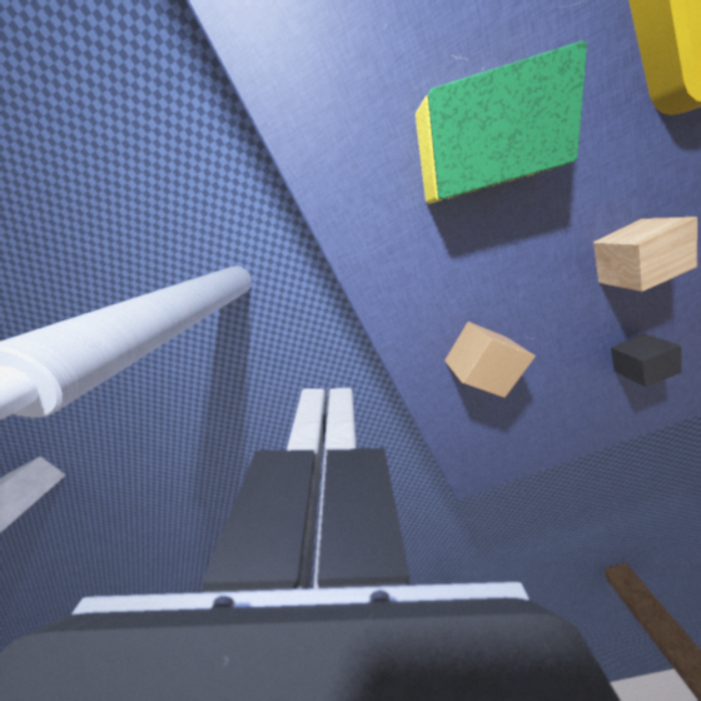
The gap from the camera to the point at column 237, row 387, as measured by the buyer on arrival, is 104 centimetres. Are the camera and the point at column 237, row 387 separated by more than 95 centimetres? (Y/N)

Y

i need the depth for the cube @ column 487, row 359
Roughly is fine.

25 centimetres

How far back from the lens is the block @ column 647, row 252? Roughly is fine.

22 centimetres

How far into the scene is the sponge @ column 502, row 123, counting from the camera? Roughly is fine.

18 centimetres

